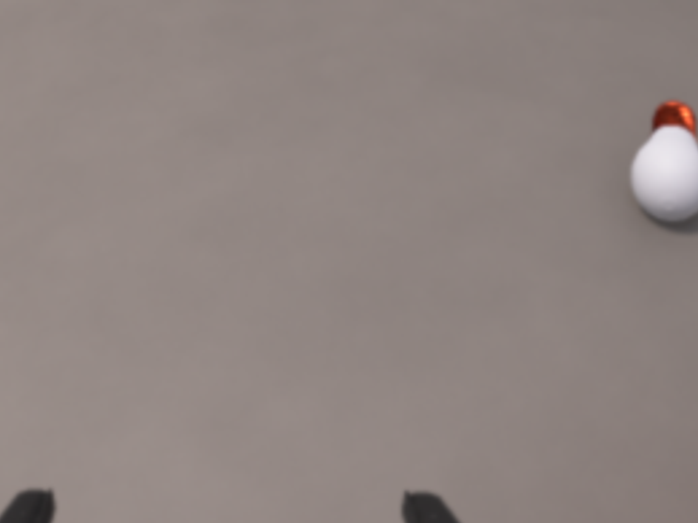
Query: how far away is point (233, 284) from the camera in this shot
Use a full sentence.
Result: The distance between the lens and point (233, 284) is 20.8 centimeters.
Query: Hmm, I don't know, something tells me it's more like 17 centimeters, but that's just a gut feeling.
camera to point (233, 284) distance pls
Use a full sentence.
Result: The depth of point (233, 284) is 20.8 centimeters.
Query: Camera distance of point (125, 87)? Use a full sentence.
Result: The distance from the camera to point (125, 87) is 29.3 centimeters.
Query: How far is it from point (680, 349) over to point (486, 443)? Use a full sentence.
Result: The 3D distance between point (680, 349) and point (486, 443) comes to 6.6 centimeters.
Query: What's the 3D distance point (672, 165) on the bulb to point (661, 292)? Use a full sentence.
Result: In the real scene, point (672, 165) on the bulb and point (661, 292) are separated by 3.9 centimeters, point to point.
